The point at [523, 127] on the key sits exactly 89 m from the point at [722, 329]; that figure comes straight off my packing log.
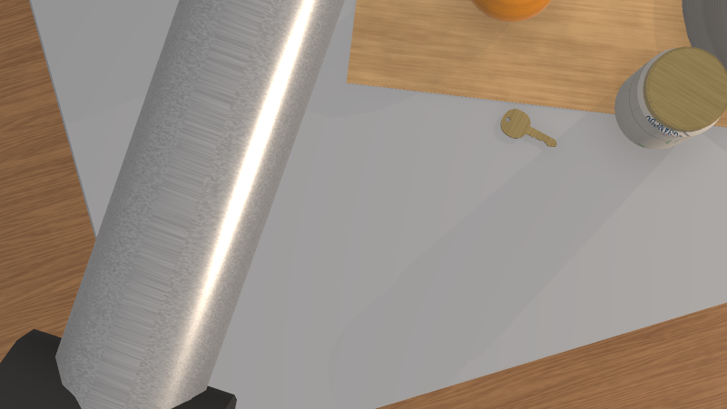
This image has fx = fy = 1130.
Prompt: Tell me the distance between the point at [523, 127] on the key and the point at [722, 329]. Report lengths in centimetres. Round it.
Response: About 89cm, going by the photo. Is 89 m a typo?

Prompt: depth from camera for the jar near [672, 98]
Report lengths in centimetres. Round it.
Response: Around 86cm

